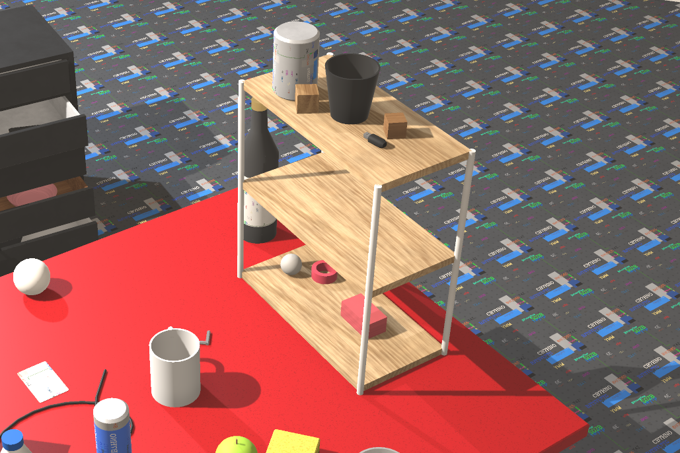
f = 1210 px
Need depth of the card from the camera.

2.03 metres

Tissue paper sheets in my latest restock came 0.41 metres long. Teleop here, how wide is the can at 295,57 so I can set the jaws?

0.07 metres

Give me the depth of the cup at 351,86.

1.86 metres

